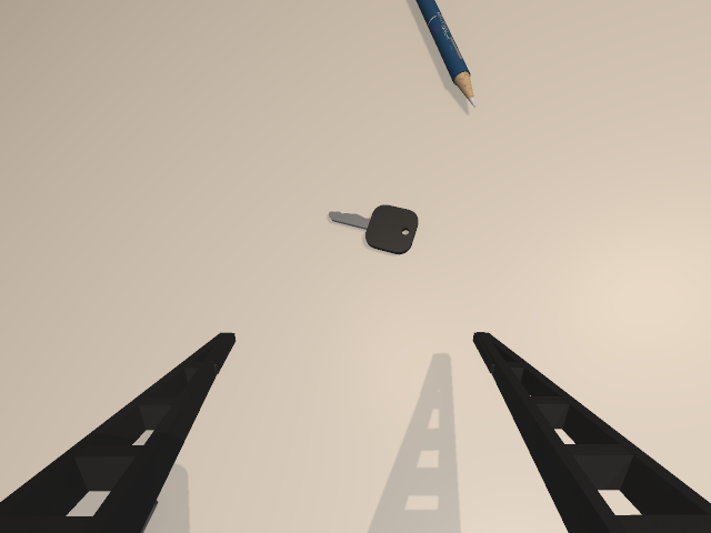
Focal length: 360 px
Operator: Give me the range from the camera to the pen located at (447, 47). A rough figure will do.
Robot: 22 cm
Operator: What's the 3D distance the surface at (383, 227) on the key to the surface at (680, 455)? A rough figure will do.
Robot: 16 cm
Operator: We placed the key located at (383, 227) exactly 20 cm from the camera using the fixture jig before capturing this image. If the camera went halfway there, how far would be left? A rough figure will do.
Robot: 10 cm
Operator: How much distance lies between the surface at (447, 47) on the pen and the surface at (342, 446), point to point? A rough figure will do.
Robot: 24 cm
